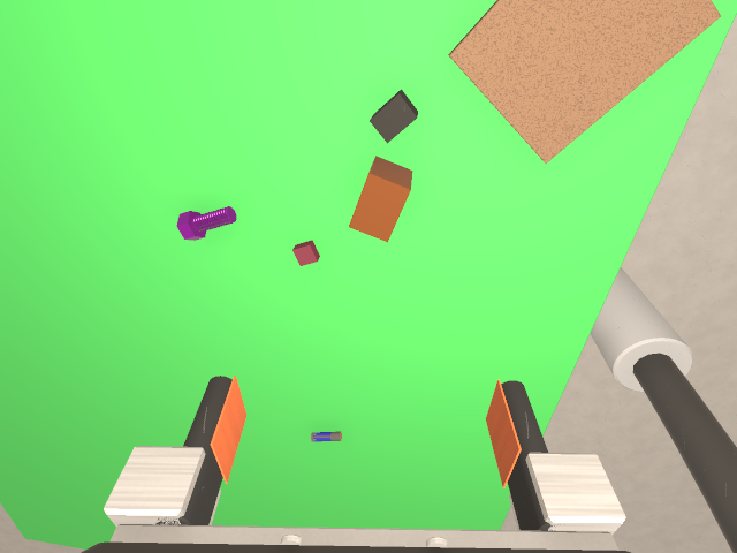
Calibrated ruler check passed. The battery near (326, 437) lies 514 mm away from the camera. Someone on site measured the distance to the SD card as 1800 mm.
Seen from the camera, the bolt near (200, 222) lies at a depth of 368 mm.
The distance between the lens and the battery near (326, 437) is 514 mm.
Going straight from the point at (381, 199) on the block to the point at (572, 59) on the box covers 158 mm.
